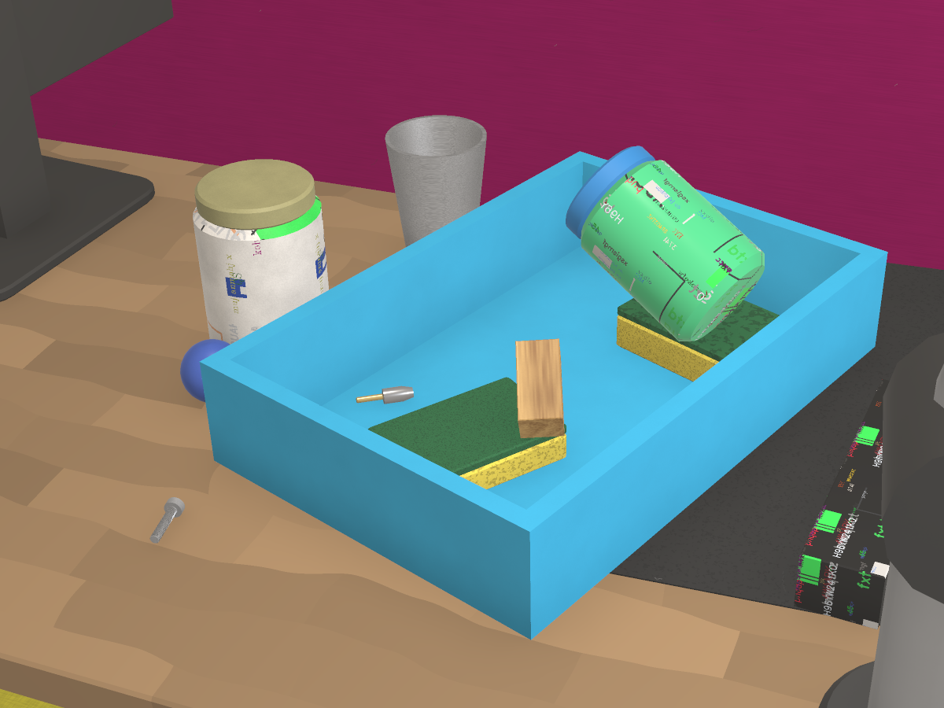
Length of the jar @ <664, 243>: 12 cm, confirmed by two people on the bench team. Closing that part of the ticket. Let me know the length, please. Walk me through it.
Real size ≈ 12.0 cm (your figure)
So the length is 12.0 cm.
